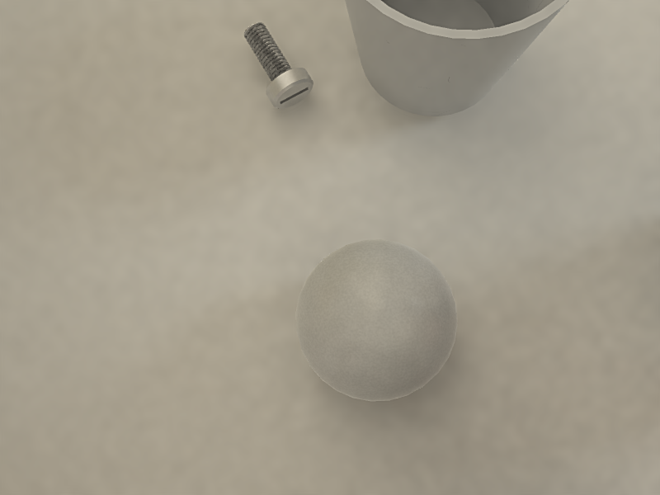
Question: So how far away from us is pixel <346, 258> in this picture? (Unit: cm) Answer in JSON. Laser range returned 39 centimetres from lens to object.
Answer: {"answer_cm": 39}

